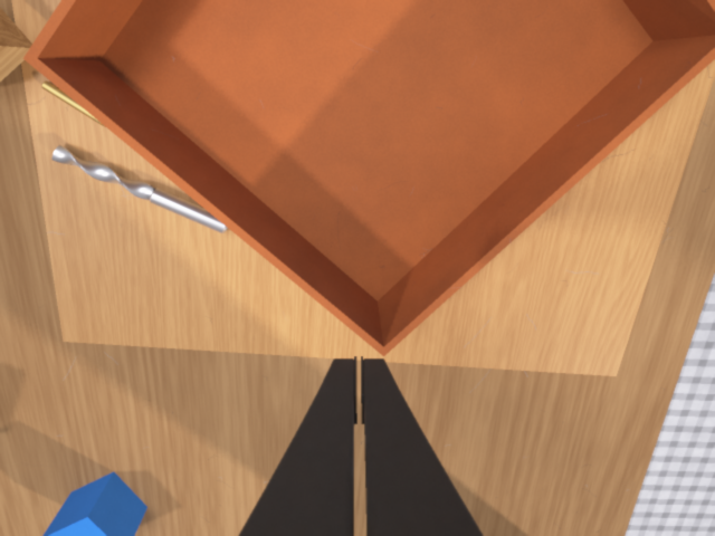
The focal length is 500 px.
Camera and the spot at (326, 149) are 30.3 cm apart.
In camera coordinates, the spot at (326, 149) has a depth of 30.3 cm.
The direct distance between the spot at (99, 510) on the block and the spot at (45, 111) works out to 28.5 cm.
